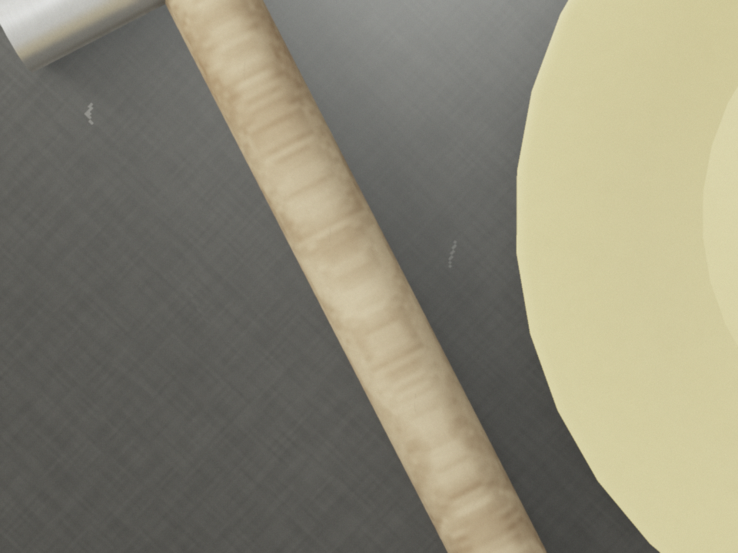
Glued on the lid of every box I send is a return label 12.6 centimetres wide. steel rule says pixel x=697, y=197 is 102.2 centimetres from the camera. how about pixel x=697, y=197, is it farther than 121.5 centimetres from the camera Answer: no
